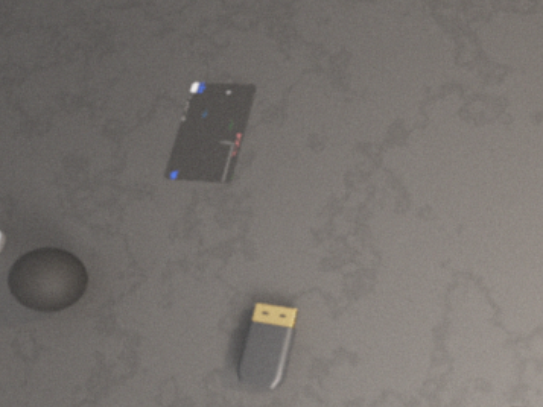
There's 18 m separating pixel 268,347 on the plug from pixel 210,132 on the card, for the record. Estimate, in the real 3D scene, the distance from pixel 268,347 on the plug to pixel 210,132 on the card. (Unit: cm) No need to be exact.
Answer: 18 m can't be right. It looks like about 18 cm.
